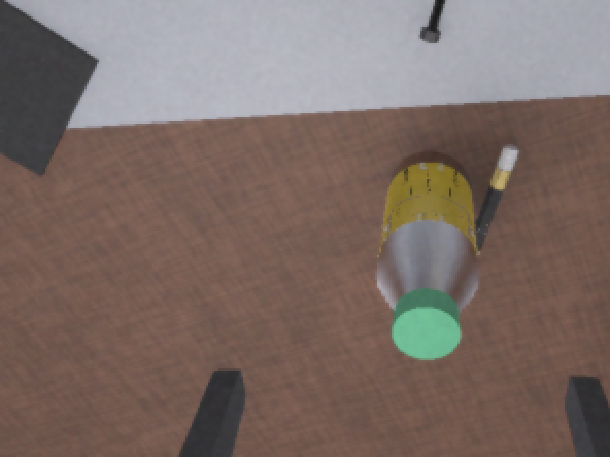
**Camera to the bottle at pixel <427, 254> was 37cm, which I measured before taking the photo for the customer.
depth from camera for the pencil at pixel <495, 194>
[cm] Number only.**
47.1

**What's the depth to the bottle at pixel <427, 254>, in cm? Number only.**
37

